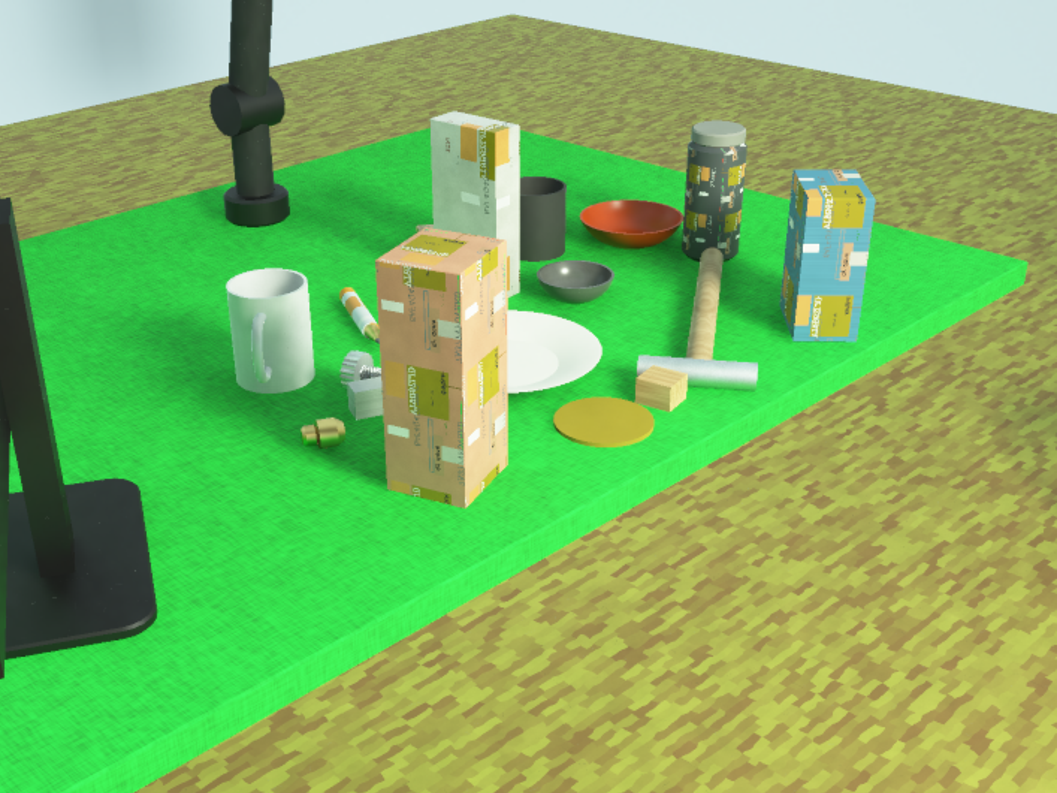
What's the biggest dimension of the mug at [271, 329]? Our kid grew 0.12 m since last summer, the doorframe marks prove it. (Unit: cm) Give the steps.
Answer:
Distance from the camera ≈ 128.9 cm
Edges: (265, 270), (275, 392)
Size in pixels = √((275 − 265)² + (392 − 270)²) = 122 px
Focal length ≈ 1360 px
Actual size = distance from the camera × size in pixels ÷ focal length = 128.9 × 122 ÷ 1360 = 11.6 cm
